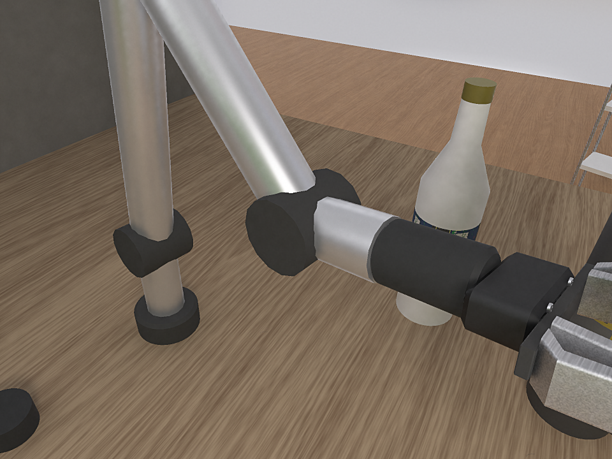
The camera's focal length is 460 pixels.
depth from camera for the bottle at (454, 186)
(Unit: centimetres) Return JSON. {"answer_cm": 47.9}
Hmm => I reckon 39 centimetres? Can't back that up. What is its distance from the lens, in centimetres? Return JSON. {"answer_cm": 47.9}
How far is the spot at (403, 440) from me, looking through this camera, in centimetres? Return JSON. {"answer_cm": 45.8}
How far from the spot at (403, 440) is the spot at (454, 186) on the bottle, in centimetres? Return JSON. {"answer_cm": 26.5}
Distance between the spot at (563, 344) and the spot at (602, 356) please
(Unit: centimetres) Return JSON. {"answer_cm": 1.4}
